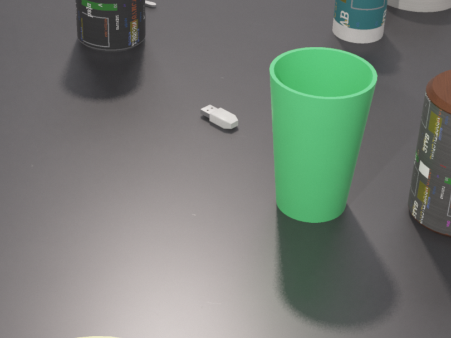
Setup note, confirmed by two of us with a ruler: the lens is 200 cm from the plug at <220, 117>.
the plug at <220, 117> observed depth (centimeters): 200
